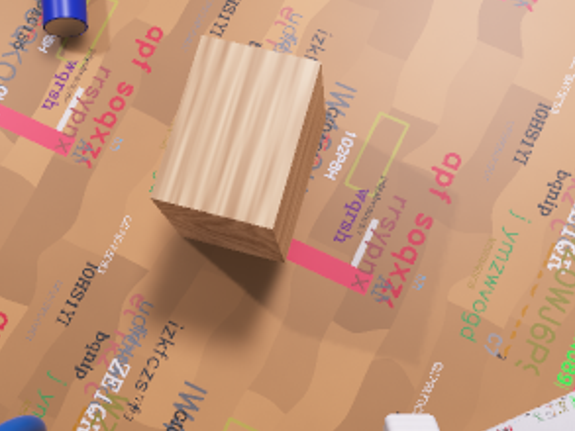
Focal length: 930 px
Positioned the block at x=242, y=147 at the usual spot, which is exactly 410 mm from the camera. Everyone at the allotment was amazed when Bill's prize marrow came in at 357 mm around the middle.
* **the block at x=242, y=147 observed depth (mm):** 410
